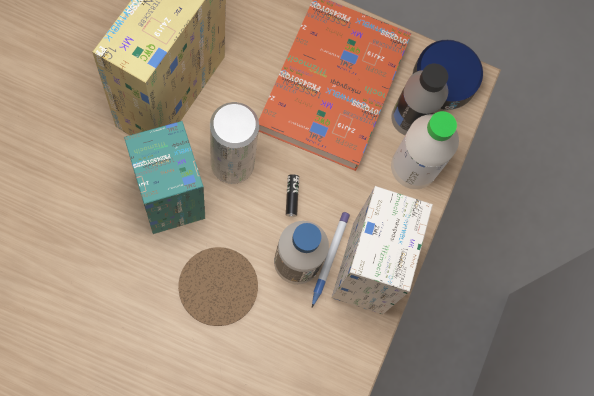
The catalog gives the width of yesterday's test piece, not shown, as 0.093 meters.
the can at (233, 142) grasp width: 0.05 meters.
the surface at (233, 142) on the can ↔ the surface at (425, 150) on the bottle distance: 0.215 meters.
